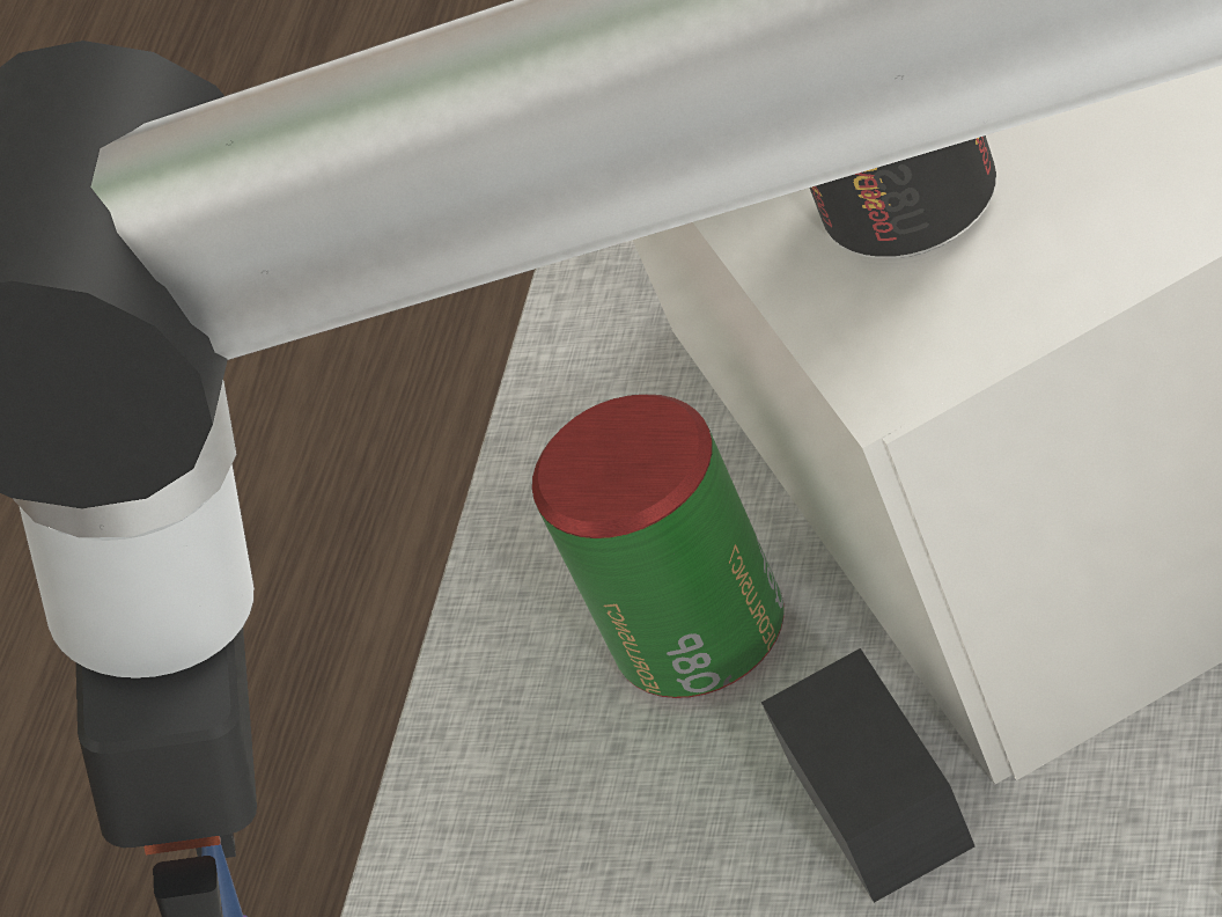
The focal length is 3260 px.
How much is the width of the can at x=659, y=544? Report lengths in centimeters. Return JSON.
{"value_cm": 7}
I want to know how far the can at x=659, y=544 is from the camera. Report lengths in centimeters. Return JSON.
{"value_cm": 126}
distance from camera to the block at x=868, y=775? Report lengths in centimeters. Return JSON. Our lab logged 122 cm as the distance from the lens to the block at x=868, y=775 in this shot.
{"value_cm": 122}
